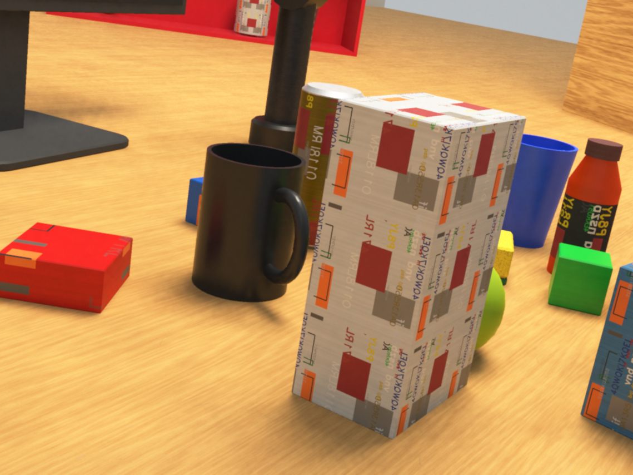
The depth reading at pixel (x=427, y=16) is 538.8 cm.
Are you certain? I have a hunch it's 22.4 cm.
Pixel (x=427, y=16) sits 538.8 cm from the camera.
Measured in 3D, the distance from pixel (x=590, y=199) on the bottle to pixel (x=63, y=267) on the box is 44 cm.
